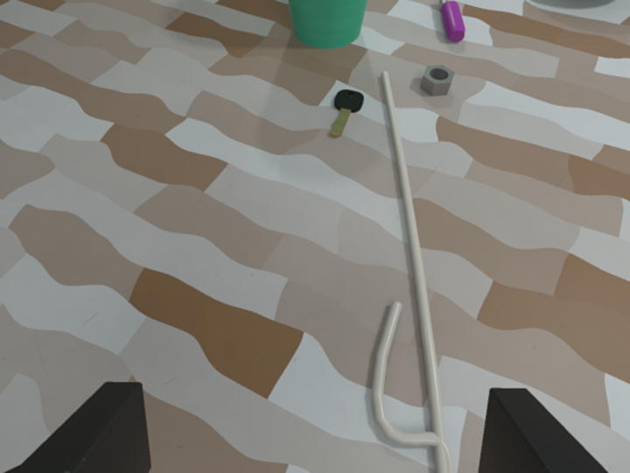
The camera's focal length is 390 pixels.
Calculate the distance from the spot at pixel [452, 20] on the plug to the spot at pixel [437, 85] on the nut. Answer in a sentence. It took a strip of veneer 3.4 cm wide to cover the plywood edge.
The straight-line distance between the spot at pixel [452, 20] on the plug and the spot at pixel [437, 85] on the nut is 7.6 cm.
